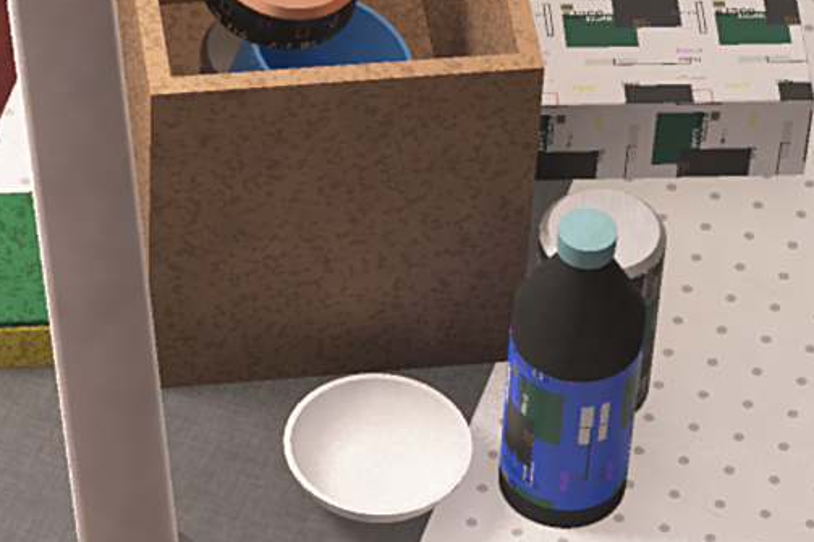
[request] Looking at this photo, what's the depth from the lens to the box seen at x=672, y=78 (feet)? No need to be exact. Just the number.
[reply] 9
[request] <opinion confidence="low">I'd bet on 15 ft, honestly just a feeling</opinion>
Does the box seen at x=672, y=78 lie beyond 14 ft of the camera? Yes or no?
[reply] No.
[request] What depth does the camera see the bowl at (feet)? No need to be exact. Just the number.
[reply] 9
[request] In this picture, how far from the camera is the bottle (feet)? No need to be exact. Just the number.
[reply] 9
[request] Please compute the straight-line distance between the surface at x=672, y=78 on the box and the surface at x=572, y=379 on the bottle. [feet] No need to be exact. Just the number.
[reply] 1
